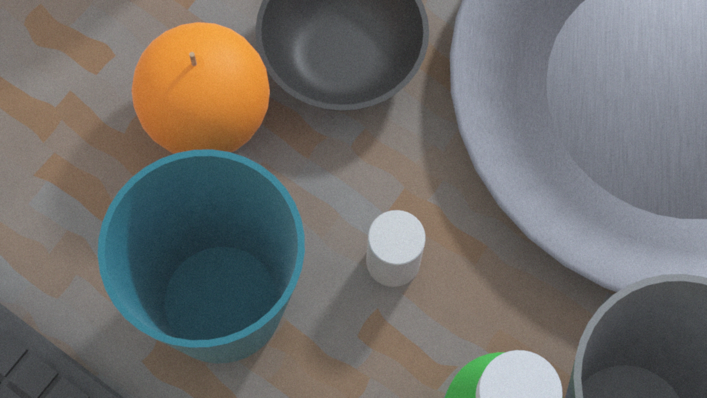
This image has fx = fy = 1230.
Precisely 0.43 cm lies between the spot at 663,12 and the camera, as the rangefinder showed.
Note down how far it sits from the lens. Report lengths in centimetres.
0.43 cm can't be right. It looks like about 65.8 cm.

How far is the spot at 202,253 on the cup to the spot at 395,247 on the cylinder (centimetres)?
About 10.1 cm

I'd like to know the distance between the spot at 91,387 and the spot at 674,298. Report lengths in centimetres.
About 26.9 cm

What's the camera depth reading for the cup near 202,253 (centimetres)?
About 61 cm

